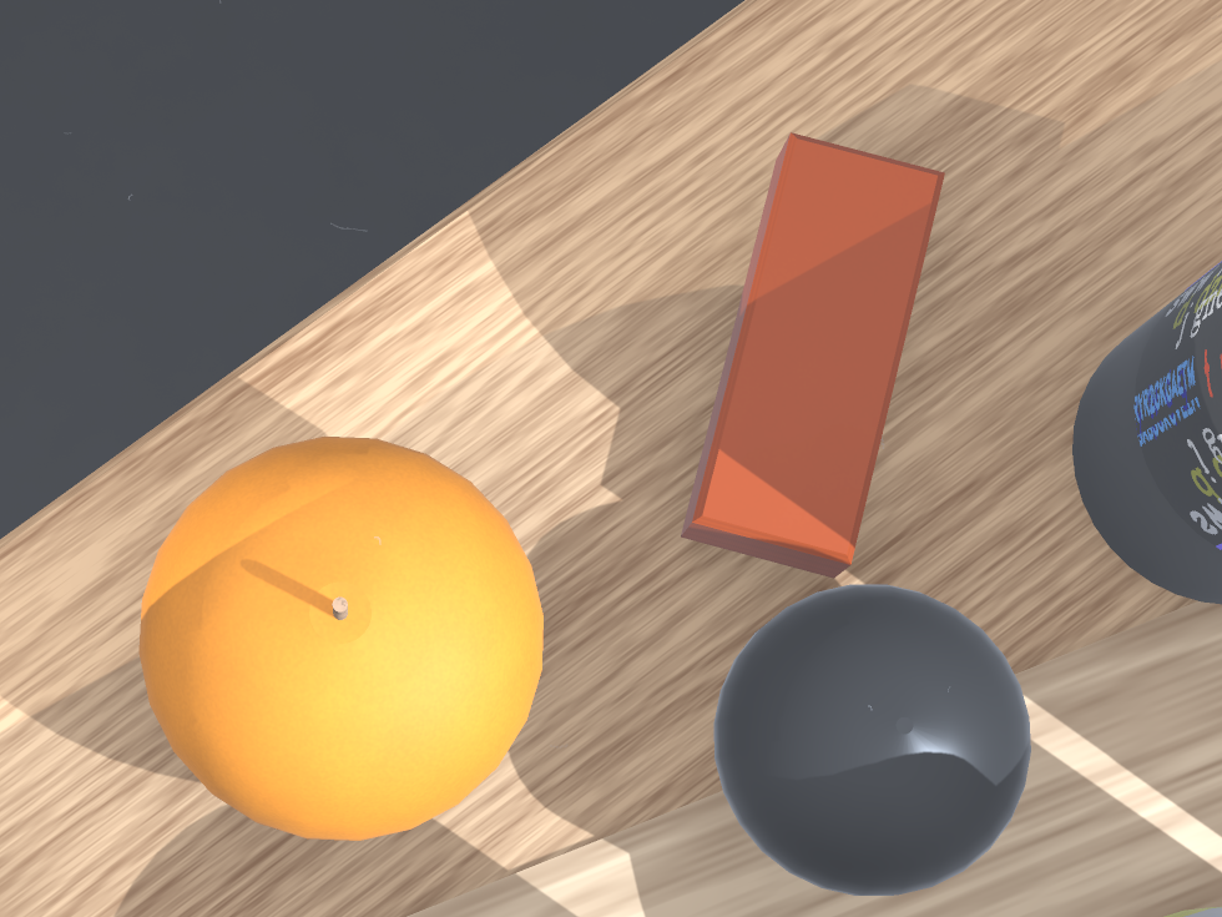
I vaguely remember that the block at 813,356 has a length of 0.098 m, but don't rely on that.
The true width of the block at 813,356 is 0.032 m.
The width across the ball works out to 0.055 m.
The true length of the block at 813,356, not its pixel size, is 0.082 m.
